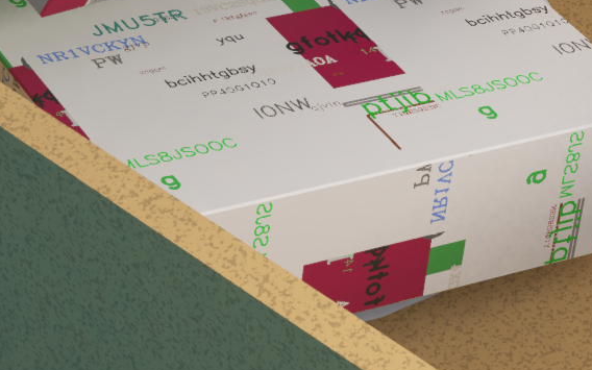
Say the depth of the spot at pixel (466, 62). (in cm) about 92 cm
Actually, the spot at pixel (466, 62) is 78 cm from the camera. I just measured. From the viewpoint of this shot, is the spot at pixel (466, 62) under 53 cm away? no
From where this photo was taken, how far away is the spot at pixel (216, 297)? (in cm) about 58 cm
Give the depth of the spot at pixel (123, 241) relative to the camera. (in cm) about 59 cm
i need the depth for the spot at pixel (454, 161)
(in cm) about 74 cm
